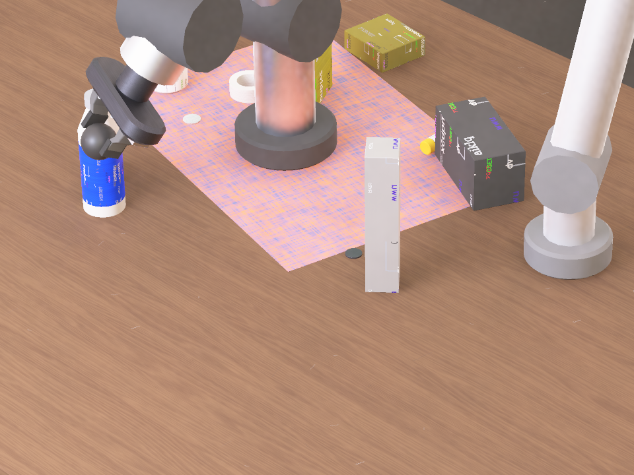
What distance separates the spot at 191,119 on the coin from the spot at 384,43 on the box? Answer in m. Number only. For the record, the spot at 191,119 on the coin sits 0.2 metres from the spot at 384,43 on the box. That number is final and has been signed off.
0.2
